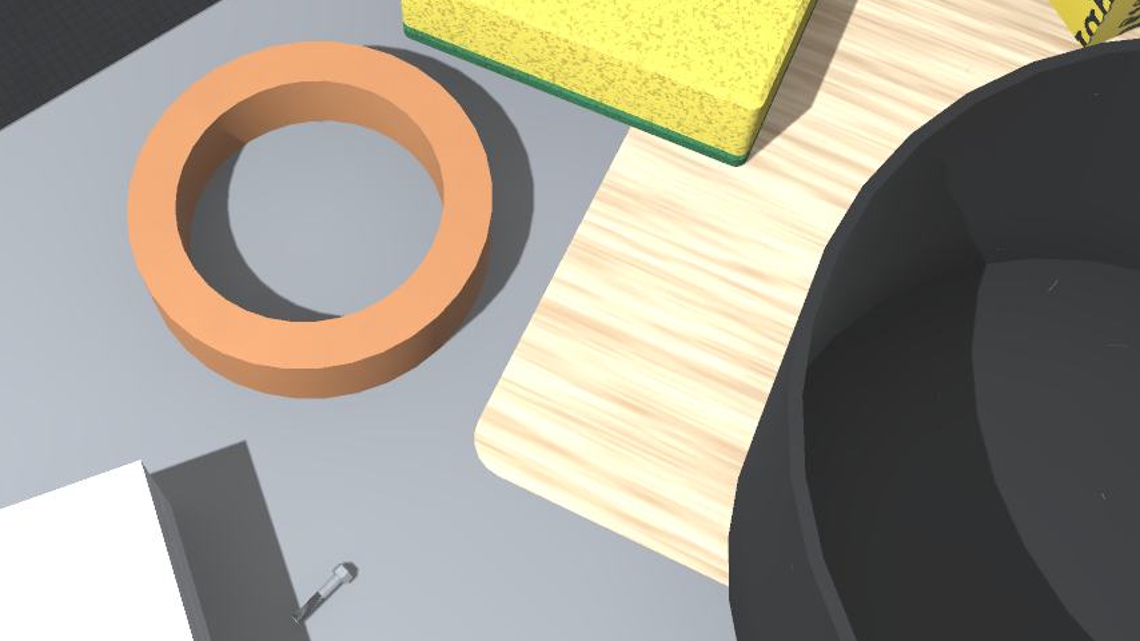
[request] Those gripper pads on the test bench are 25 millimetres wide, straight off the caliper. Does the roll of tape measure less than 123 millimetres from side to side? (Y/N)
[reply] Y
